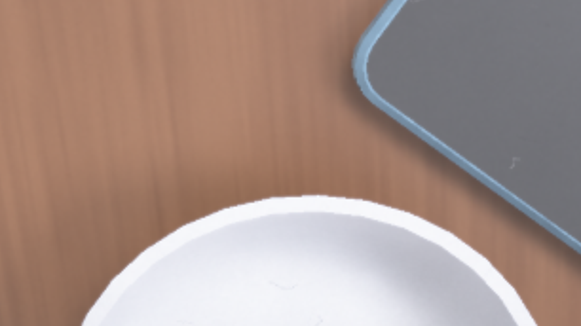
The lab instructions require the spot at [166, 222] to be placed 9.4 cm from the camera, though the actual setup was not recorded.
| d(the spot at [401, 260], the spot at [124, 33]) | 7.5 cm. |
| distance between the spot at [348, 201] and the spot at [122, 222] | 5.6 cm. |
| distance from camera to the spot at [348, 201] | 14.5 cm. |
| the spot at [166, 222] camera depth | 17.3 cm. |
